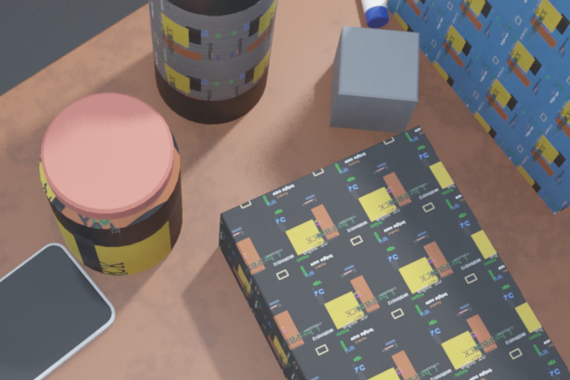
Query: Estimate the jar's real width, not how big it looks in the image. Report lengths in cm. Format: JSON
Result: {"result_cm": 8.6}
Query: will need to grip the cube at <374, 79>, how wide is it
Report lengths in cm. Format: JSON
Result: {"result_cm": 6.4}
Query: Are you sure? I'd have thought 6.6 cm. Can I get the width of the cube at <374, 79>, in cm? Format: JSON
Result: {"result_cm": 6.4}
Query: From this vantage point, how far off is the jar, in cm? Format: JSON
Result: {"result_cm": 60}
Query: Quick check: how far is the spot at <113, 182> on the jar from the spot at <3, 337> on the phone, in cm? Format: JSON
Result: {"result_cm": 16}
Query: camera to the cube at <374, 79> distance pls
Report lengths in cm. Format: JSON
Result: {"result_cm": 70.5}
